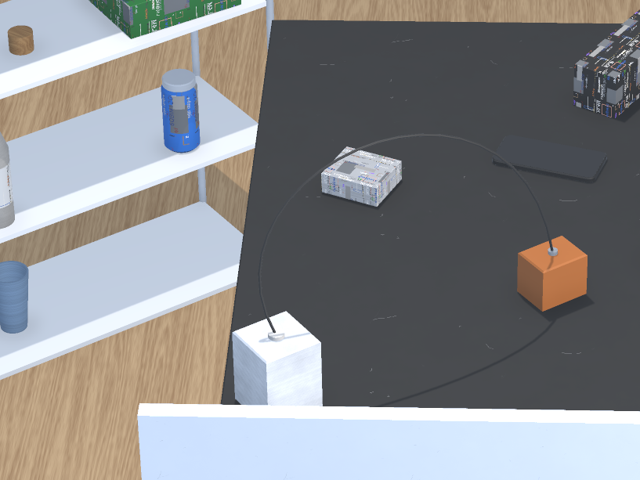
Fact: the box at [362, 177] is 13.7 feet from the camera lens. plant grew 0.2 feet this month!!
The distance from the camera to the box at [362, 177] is 13.7 feet.
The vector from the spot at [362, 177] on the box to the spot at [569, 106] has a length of 1.2 feet.
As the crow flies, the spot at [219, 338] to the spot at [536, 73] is 3.5 feet.
